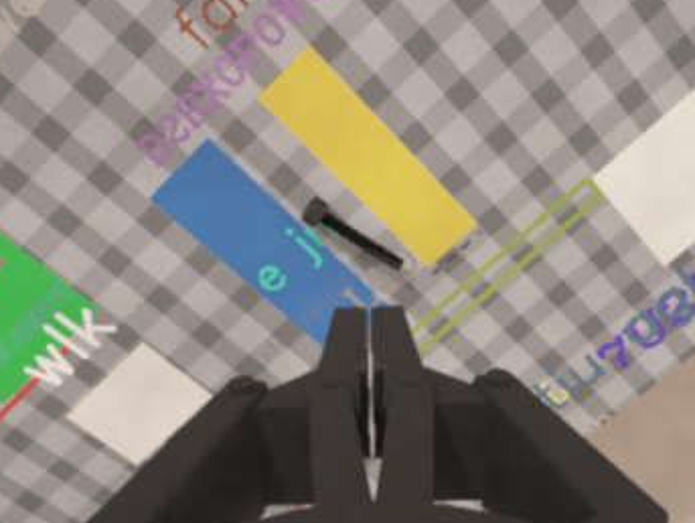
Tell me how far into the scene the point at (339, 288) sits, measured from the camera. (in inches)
10
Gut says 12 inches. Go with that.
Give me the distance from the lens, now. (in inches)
10
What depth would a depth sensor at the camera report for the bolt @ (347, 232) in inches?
10
